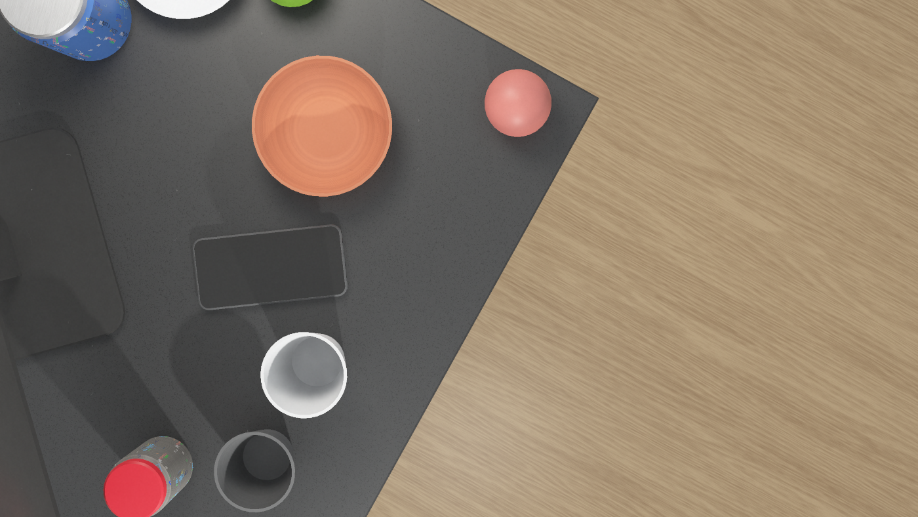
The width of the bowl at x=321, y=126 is 13.9 cm.
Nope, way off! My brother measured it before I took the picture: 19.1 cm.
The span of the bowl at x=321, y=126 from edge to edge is 19.1 cm.
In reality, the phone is 10 cm wide.
